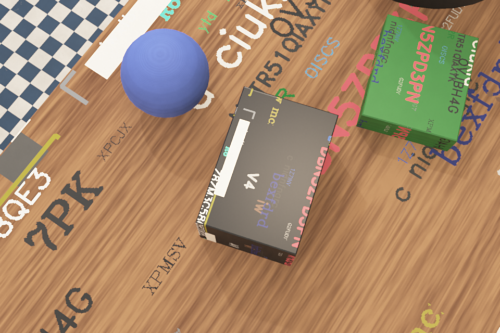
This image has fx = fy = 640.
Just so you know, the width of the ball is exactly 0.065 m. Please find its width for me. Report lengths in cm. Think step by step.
Actual size ≈ 6.5 cm, as given
There's nothing to calculate: the width is 6.5 cm.
